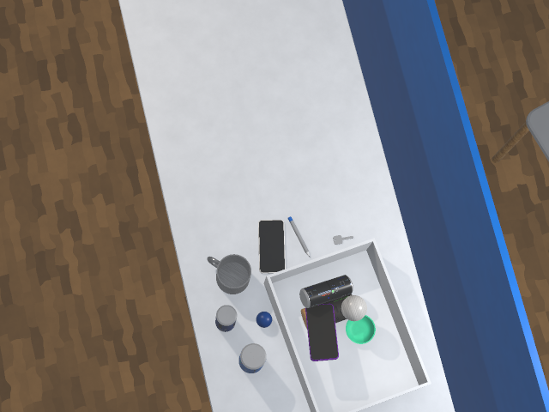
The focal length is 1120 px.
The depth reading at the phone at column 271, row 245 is 3.01m.
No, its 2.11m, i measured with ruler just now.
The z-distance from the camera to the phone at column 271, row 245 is 2.11m.
